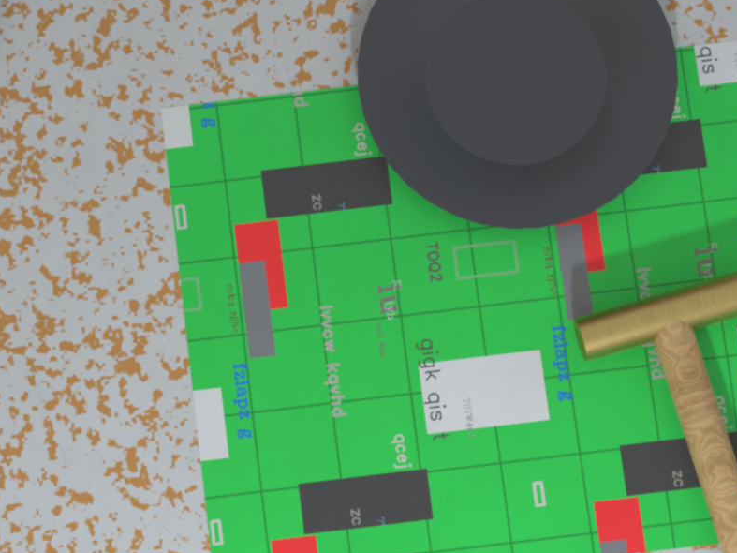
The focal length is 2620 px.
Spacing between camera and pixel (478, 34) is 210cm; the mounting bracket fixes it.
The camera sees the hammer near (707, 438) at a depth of 201cm.
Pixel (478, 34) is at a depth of 210cm.
